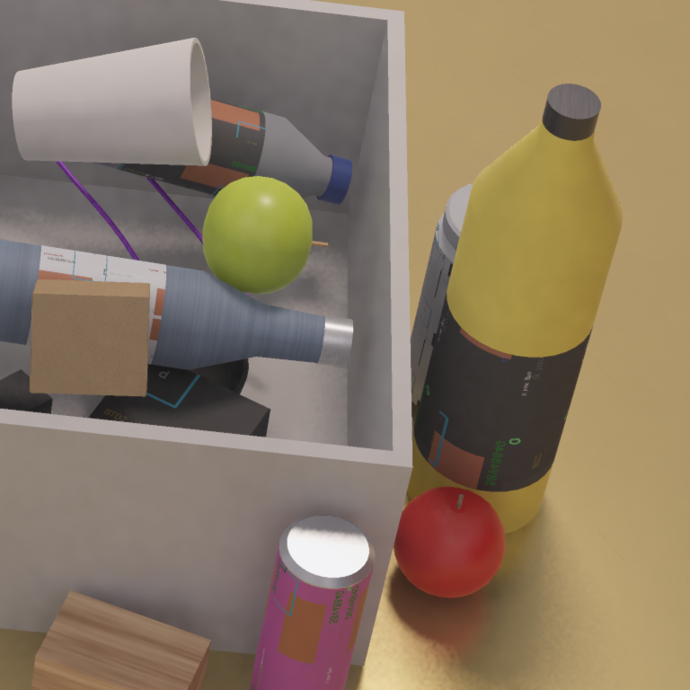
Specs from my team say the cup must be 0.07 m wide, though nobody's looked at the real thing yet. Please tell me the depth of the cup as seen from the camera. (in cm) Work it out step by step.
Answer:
True size ≈ 6.5 cm
Edge pixels: (112, 54), (112, 162)
Size in pixels = 162 − 54 = 108 px
Focal length ≈ 3130 px
Depth = focal length × true size ÷ size in pixels = 3130 × 6.5 ÷ 108 = 188.4 cm
